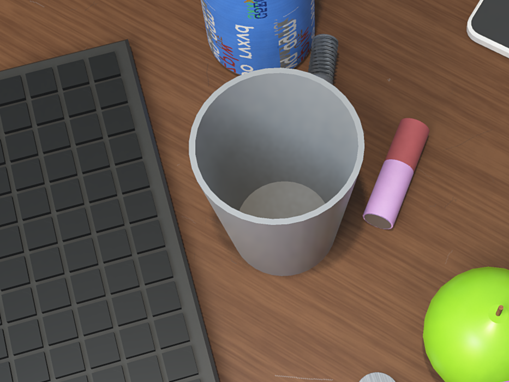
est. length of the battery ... 0.067 metres.
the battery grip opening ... 0.018 metres.
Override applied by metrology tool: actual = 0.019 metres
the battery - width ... 0.019 metres.
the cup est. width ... 0.09 metres.
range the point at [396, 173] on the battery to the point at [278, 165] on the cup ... 0.072 metres.
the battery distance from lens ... 0.684 metres.
